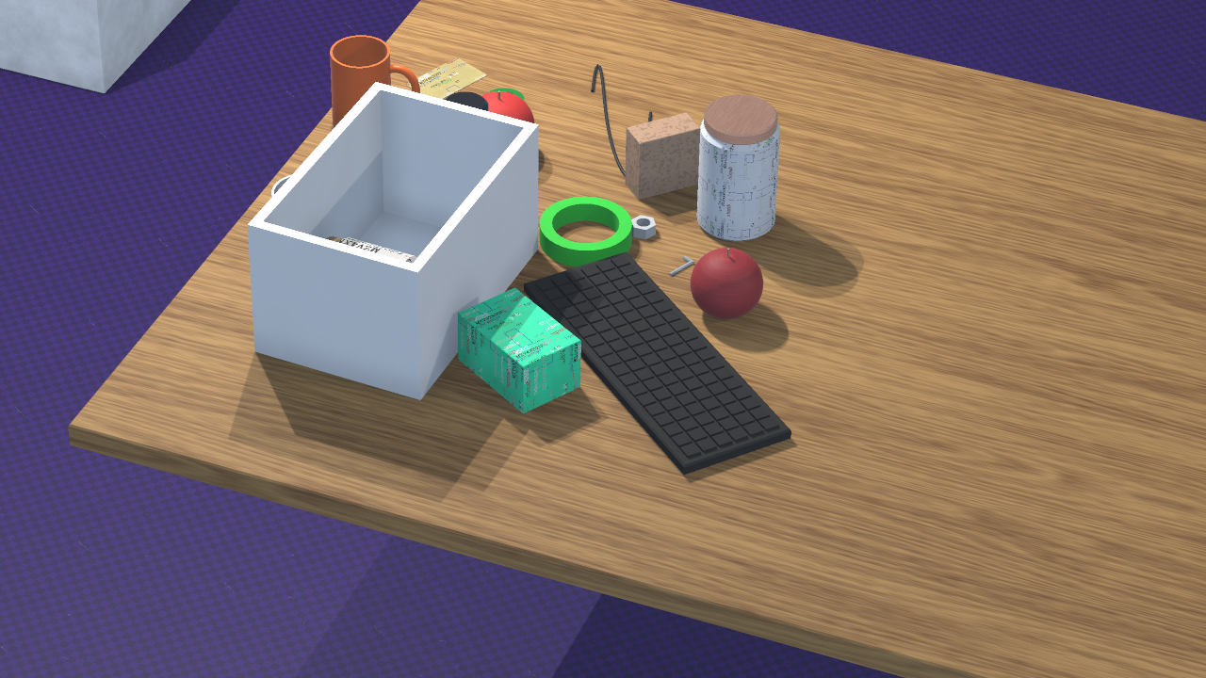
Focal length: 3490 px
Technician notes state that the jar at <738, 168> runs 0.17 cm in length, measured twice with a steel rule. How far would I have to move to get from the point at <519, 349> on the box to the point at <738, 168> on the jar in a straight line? 0.37 m
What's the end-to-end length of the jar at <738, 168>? 0.17 cm can't be right. It looks like about 0.17 m.
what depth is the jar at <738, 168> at 3.89 m
